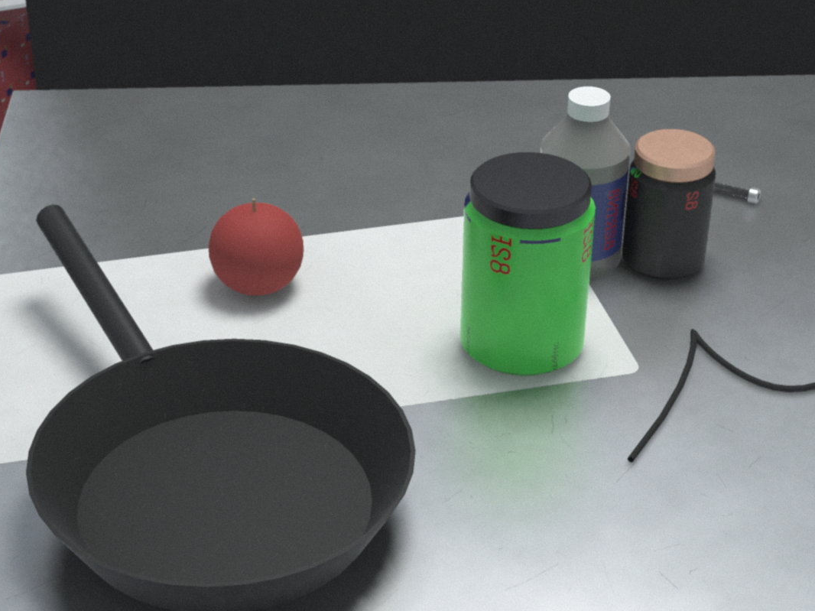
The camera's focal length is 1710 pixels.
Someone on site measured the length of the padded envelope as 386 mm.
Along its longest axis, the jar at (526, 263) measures 153 mm.
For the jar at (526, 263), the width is 85 mm.
